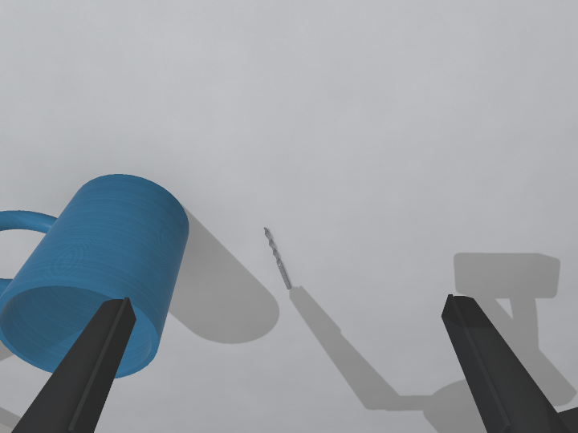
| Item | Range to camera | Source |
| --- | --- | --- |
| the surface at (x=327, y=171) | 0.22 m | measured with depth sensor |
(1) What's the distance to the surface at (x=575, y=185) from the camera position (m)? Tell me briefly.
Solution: Depth: 0.231 m.
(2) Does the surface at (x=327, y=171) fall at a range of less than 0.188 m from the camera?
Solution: No
